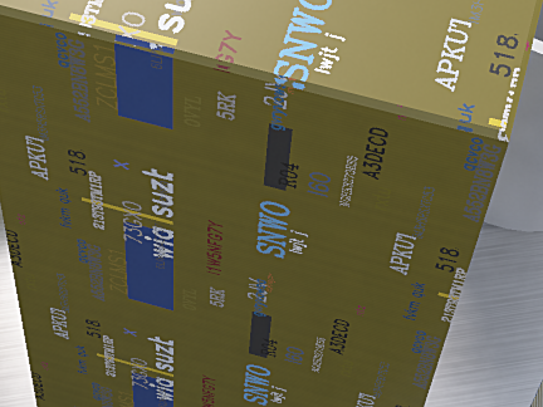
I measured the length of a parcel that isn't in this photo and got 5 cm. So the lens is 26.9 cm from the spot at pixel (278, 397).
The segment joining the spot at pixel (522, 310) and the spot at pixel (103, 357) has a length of 17 cm.
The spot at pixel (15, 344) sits 40.6 cm from the camera.
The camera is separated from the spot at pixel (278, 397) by 26.9 cm.
